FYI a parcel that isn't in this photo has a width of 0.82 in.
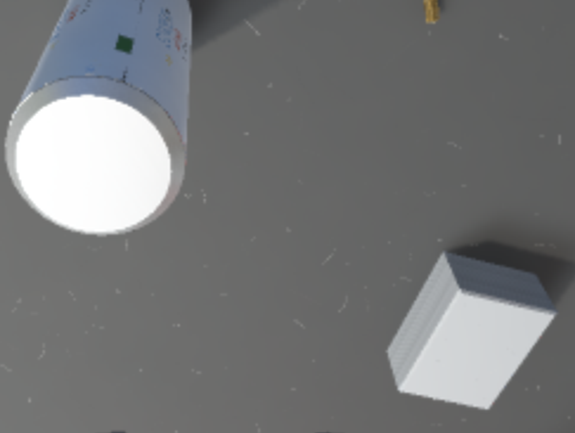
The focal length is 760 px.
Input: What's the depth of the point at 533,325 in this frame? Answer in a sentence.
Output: It's 15.9 in away.
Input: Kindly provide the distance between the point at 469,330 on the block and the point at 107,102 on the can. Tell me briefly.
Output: Around 10.1 in, point to point.
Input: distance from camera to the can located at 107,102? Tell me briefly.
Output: 8.3 in, roughly.
